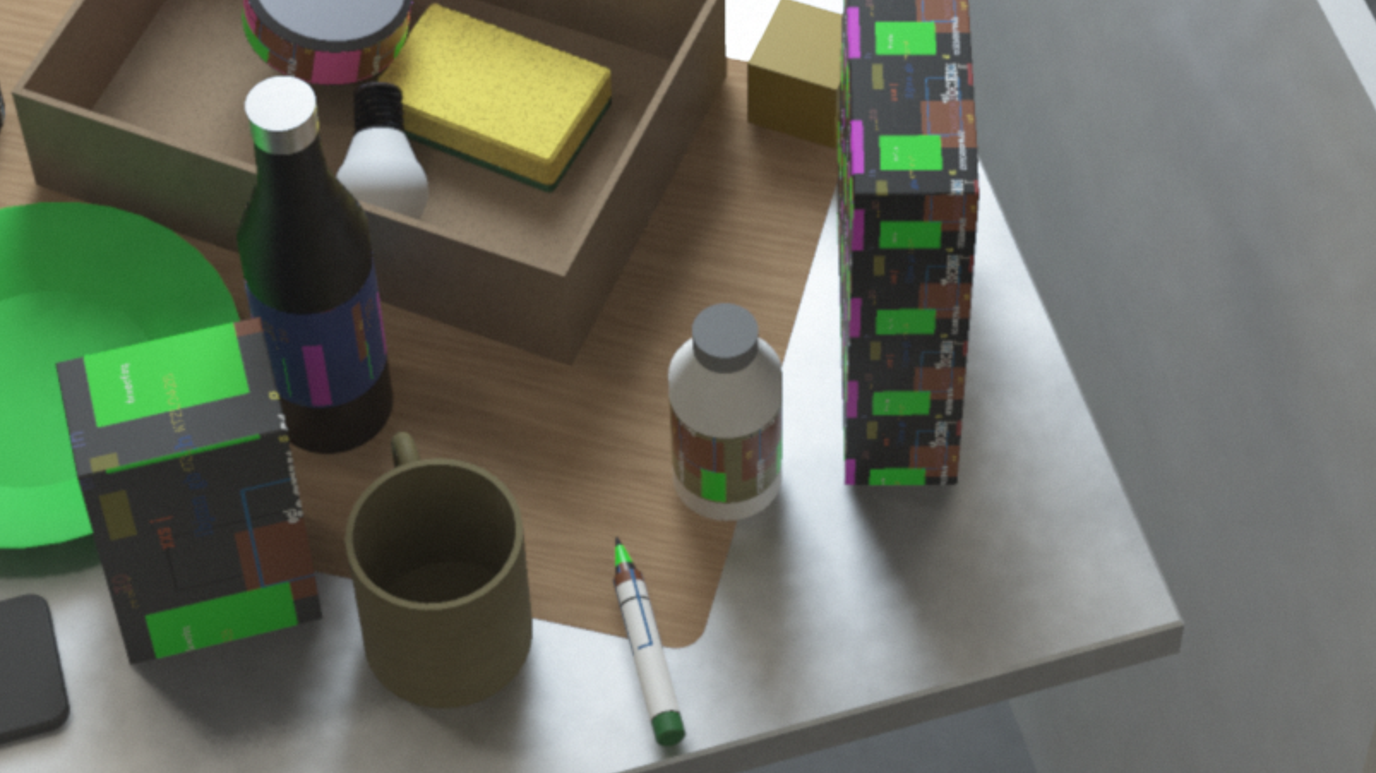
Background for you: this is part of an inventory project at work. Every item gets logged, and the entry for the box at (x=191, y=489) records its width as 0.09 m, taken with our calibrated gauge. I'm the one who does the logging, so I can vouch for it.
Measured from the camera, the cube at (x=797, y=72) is 1.76 m away.
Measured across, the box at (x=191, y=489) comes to 0.09 m.
